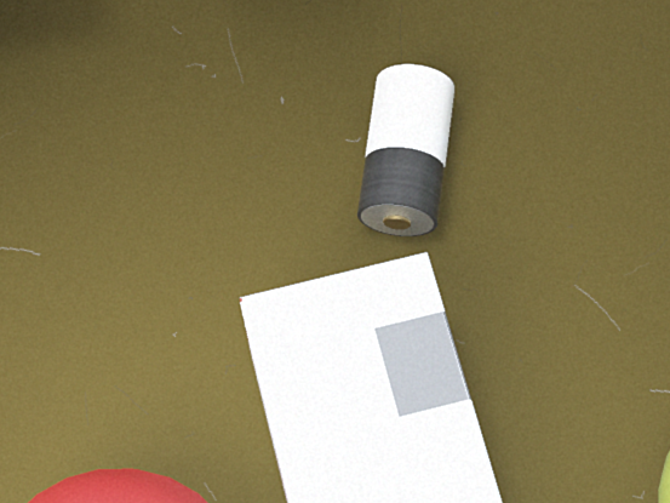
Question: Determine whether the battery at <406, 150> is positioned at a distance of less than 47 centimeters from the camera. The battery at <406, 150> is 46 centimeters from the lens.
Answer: yep

